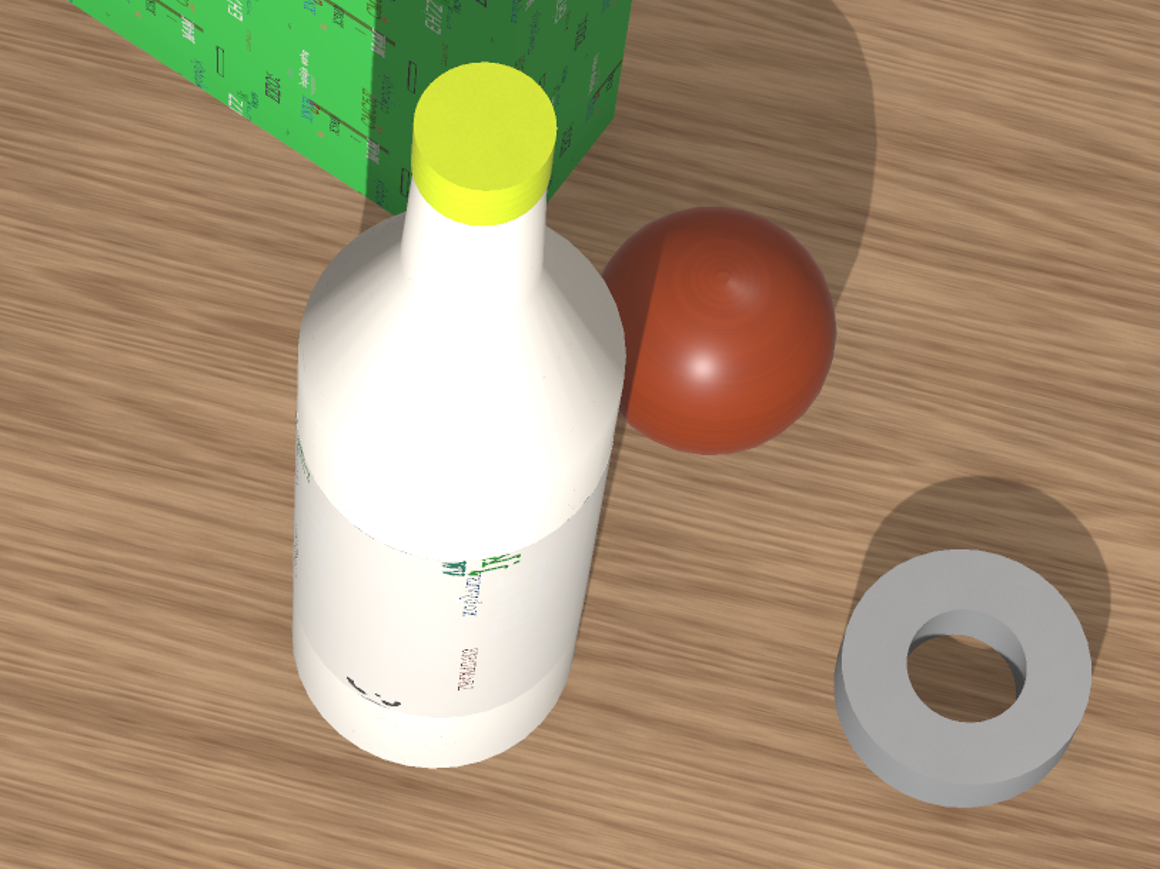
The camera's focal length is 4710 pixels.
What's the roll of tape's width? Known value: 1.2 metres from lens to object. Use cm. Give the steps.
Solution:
Depth ≈ 120.0 cm (as stated)
Opposite edges: (846, 632), (1078, 725)
Size in the image = √((1078 - 846)² + (725 - 632)²) = 250 px
True size = depth · size in the image / focal length = 120.0 · 250 / 4710 = 6.4 cm
